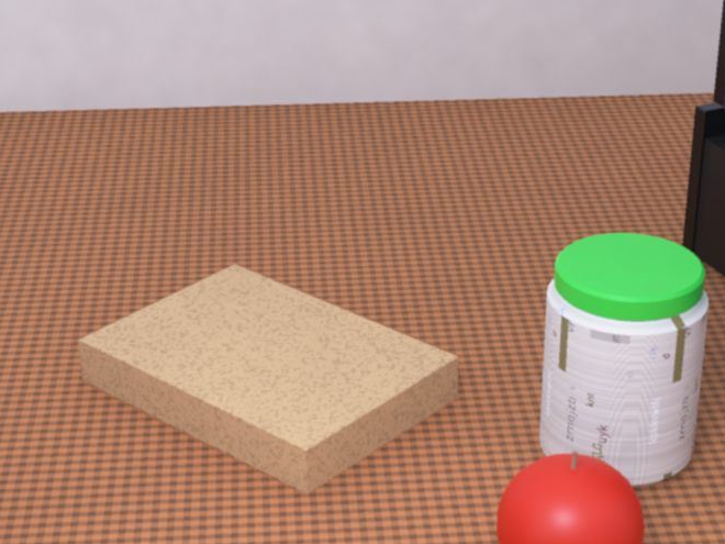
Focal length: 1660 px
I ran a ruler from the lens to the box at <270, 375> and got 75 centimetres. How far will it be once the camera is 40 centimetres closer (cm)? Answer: 35 centimetres
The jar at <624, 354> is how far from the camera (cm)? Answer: around 67 centimetres
